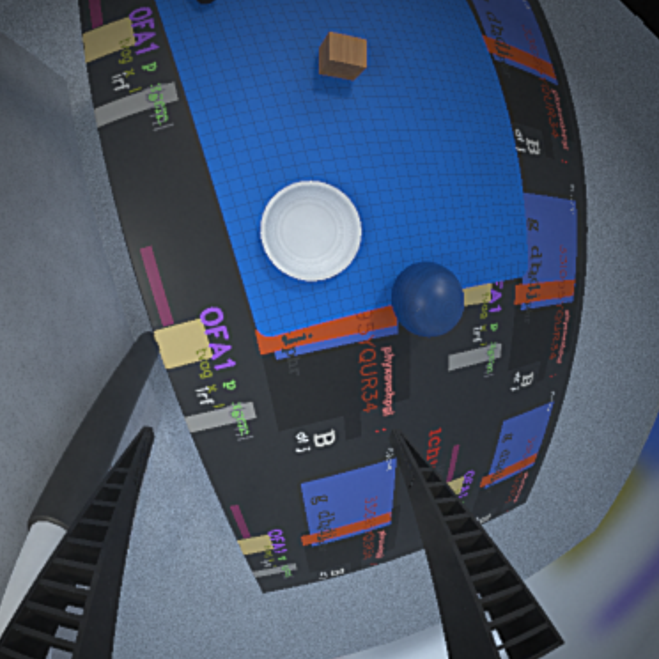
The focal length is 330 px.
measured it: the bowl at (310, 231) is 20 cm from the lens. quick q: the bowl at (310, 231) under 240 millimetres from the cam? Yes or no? yes
